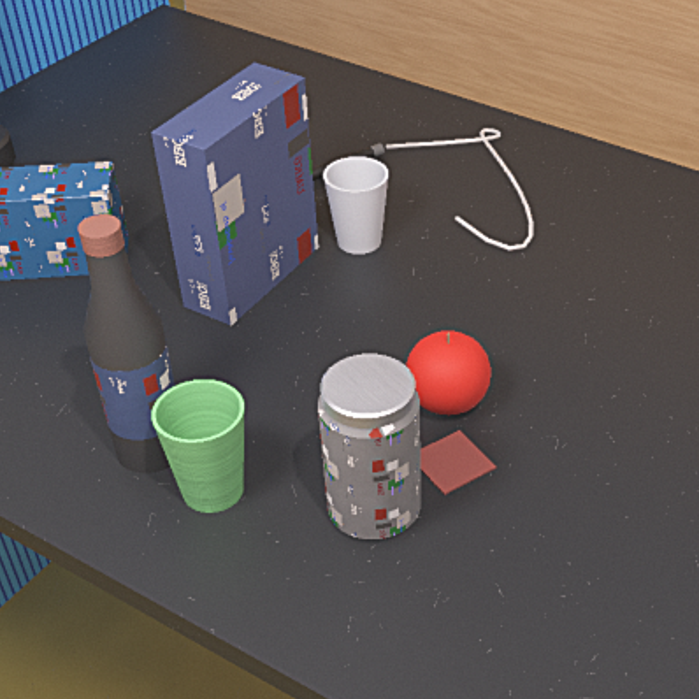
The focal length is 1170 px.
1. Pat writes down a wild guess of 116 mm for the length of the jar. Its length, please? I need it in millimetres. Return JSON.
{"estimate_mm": 149}
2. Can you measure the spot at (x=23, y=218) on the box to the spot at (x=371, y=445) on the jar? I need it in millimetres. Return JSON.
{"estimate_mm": 499}
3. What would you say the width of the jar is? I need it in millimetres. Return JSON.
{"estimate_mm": 73}
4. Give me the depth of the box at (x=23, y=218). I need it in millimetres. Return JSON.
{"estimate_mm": 1140}
